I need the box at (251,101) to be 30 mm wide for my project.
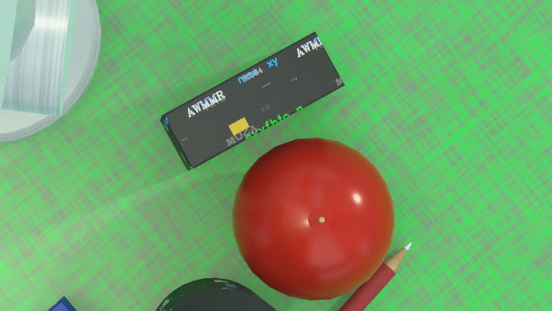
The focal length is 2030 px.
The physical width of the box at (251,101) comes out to 28 mm.
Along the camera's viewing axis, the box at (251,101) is 935 mm out.
